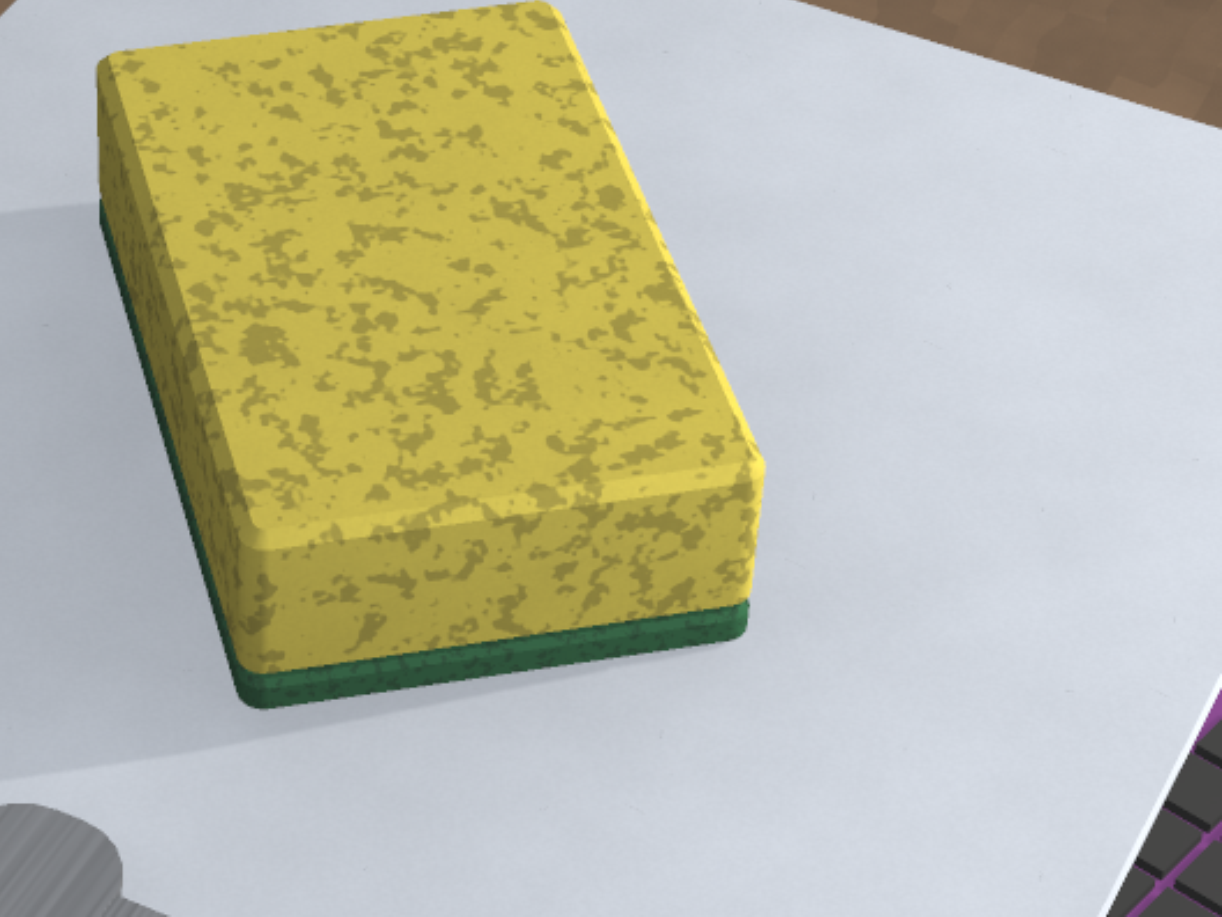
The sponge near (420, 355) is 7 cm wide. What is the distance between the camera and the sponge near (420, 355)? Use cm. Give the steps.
True span ≈ 7.0 cm (given)
Edge pixels: (150, 386), (692, 306)
Span in pixels = √((692 - 150)² + (386 - 306)²) = 548 px
Focal length ≈ 4150 px
Depth = focal length × true span / span in pixels = 4150 × 7.0 / 548 = 53.0 cm
